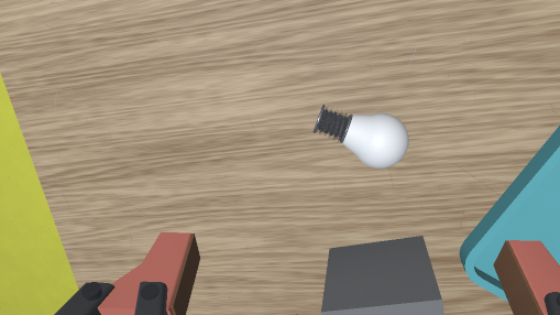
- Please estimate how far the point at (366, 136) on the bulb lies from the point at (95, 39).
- In the real scene, the point at (366, 136) on the bulb and the point at (95, 39) are separated by 16.9 centimetres, point to point.
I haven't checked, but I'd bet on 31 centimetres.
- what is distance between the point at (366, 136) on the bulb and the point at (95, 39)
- The vector from the point at (366, 136) on the bulb to the point at (95, 39) has a length of 16.9 centimetres.
